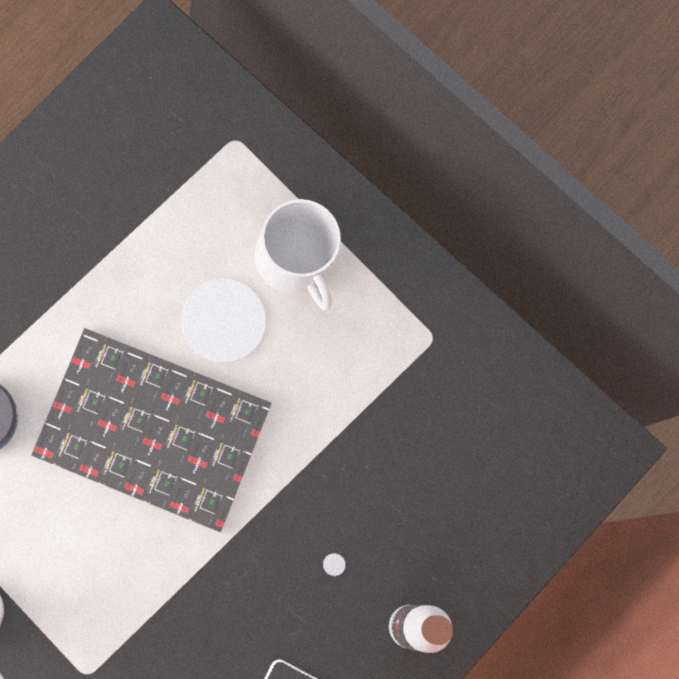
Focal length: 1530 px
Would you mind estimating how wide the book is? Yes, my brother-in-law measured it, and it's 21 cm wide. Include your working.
Real span ≈ 21.0 cm, as given
There's nothing to calculate: the width is 21.0 cm.
